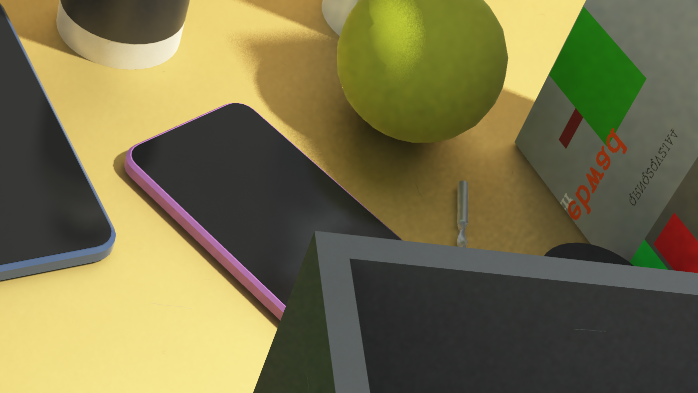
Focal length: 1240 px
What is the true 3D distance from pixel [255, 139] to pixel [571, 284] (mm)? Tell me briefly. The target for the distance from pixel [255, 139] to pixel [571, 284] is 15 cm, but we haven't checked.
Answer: That's roughly 211 mm.
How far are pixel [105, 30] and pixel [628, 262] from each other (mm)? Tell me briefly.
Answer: That's roughly 251 mm.
